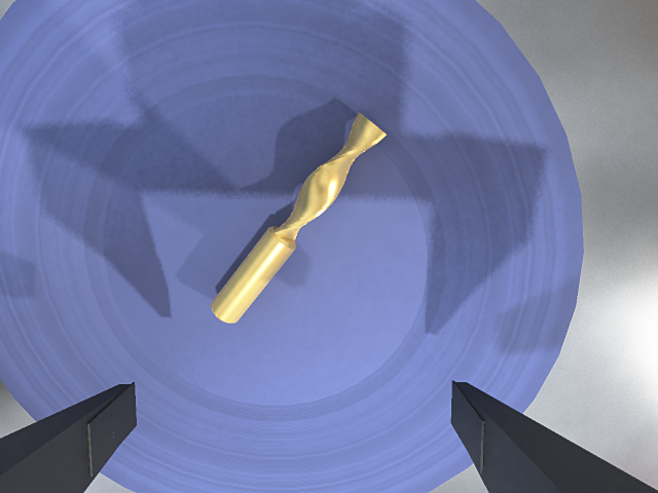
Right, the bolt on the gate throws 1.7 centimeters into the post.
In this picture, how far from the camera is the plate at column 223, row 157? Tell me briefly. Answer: Around 15 centimeters.
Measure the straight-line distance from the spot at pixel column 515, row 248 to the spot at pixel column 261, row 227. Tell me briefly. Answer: roughly 9.3 centimeters
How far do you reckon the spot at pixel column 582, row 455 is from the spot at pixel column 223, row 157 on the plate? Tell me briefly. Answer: The distance is about 13.5 centimeters.
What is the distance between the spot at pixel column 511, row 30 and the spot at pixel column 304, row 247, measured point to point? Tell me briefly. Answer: Estimated: 10.4 centimeters.
